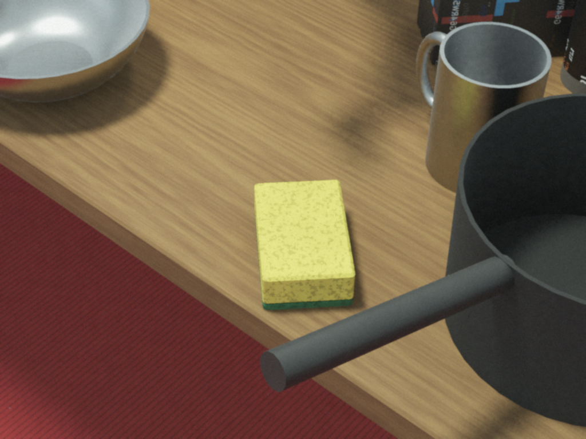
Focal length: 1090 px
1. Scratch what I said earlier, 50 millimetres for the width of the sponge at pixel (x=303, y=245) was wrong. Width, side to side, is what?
64 millimetres
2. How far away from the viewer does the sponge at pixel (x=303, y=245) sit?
759 millimetres
